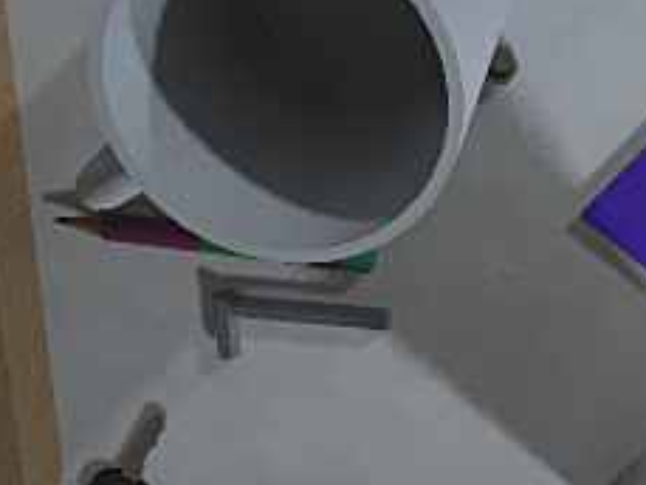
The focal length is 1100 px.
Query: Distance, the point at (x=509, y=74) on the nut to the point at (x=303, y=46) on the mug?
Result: It's about 58 mm.
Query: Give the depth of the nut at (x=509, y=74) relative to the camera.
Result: 297 mm from the camera.
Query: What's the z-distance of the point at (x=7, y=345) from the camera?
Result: The depth is 365 mm.
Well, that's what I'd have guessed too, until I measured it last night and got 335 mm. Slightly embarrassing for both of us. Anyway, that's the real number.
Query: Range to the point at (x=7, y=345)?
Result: The camera is 335 mm from the point at (x=7, y=345).
